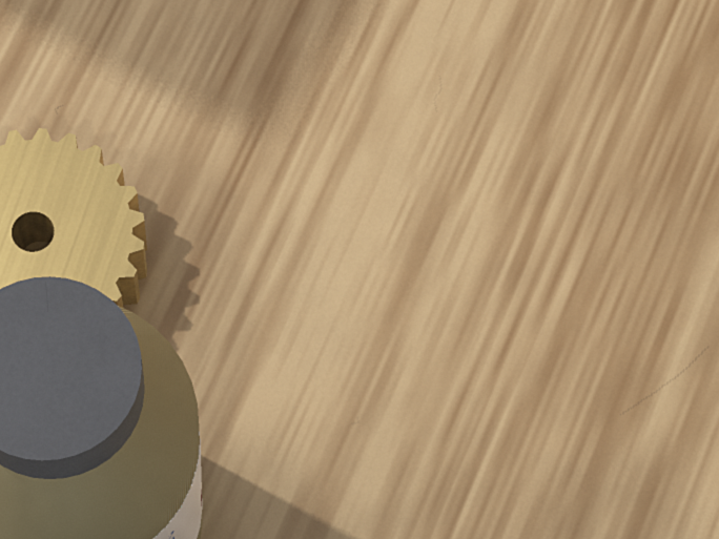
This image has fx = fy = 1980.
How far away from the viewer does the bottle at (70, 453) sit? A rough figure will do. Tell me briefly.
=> Around 30 cm.
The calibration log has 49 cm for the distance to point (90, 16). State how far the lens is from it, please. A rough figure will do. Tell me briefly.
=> It's 49 cm, as stated.
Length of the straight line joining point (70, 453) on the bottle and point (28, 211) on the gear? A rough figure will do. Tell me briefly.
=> 14 cm
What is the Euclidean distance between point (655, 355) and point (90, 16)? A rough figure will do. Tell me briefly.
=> It comes to 16 cm.
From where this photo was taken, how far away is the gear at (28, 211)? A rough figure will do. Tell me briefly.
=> 45 cm.
